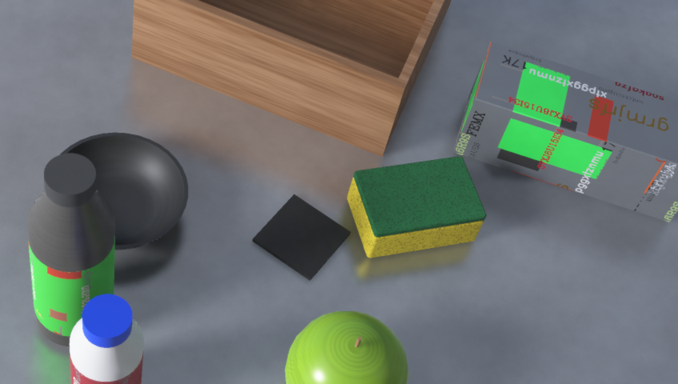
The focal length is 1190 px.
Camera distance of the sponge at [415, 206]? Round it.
Maybe 35in.

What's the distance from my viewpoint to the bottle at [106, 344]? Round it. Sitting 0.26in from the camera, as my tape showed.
I think there's been a mix-up: it looks like 28in, not 0.26in.

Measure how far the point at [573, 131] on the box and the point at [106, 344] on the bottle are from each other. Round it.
Close to 16in.

